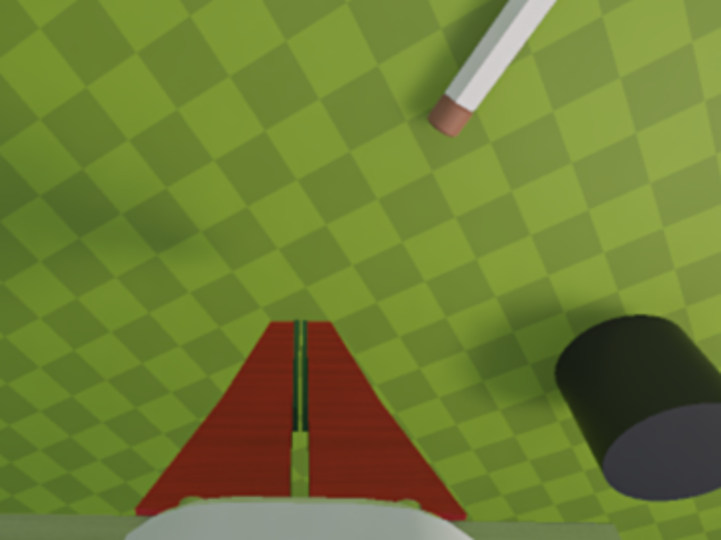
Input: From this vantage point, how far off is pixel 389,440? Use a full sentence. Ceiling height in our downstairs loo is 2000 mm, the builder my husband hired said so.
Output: The distance from the camera to pixel 389,440 is 117 mm.
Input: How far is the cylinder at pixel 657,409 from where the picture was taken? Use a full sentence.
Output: The z-distance from the camera to the cylinder at pixel 657,409 is 181 mm.
